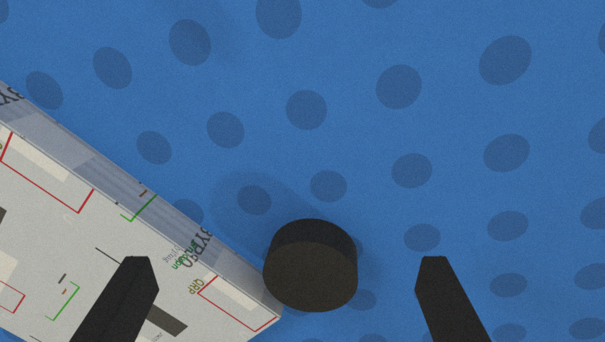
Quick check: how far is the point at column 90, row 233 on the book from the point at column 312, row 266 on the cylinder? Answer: 12.2 cm
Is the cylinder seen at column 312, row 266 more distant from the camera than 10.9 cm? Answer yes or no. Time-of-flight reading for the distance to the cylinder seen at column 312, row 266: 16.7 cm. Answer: Yes.
